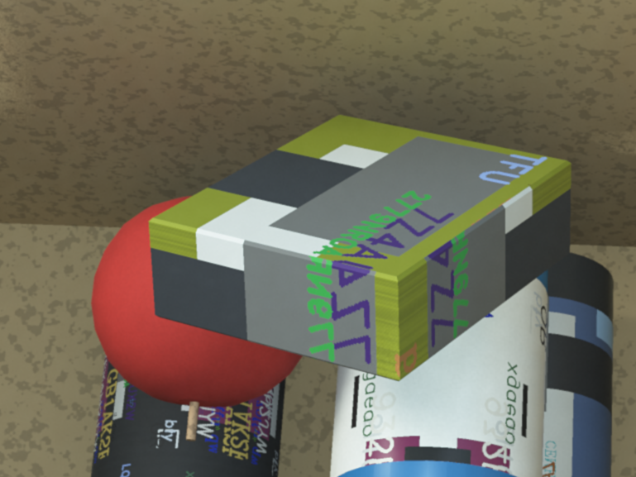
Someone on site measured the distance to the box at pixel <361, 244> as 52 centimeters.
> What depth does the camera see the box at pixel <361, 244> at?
52 centimeters
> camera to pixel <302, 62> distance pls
60.3 centimeters
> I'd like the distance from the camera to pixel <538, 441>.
58.9 centimeters
